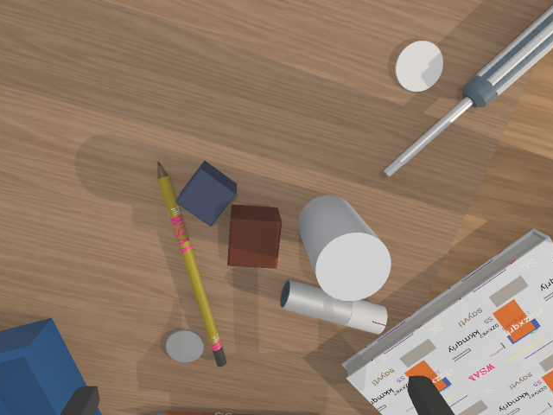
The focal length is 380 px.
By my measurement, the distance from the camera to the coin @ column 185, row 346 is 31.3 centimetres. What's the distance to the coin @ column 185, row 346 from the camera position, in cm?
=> 31.3
